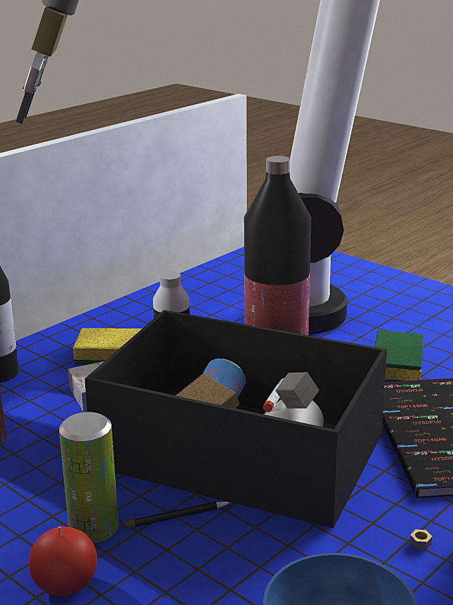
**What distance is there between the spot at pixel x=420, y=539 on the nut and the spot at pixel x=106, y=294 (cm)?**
~83.2 centimetres

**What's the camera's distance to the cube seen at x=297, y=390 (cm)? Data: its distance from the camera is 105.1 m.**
Roughly 105.1 centimetres. The 105.1 m figure must have the wrong number or unit.

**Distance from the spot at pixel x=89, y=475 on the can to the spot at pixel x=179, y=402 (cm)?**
~13.3 centimetres

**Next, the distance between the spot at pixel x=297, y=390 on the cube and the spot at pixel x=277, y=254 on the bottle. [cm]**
~22.1 centimetres

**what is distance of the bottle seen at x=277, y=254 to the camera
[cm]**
~120.3 centimetres

